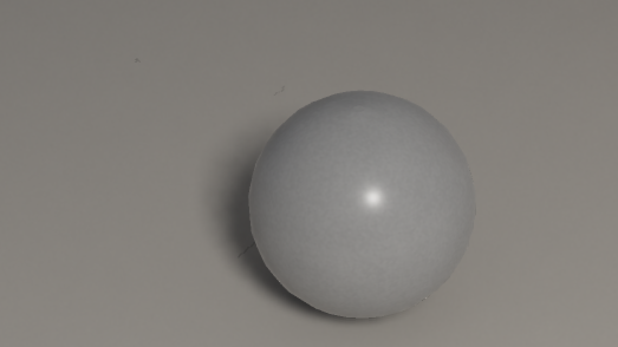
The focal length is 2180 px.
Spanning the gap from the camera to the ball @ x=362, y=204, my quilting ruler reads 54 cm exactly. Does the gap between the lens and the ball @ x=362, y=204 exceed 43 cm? yes
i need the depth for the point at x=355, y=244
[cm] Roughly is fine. 54 cm
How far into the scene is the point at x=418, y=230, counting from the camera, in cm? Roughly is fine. 54 cm
